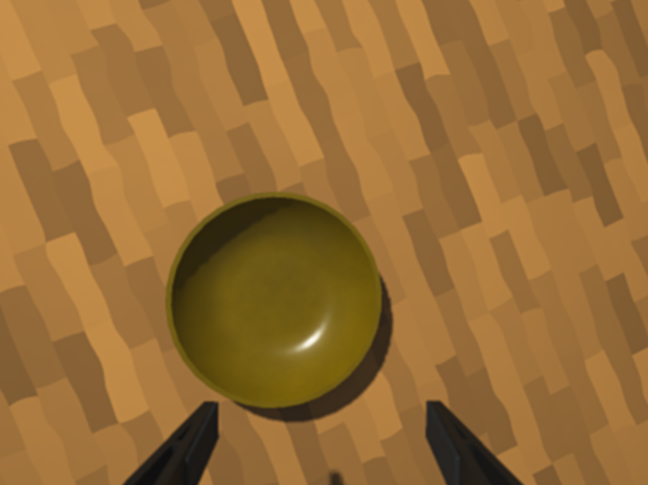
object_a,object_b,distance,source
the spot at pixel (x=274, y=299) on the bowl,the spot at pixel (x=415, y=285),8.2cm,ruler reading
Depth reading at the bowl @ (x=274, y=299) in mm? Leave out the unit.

253

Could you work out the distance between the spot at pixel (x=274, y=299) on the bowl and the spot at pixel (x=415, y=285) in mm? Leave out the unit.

82

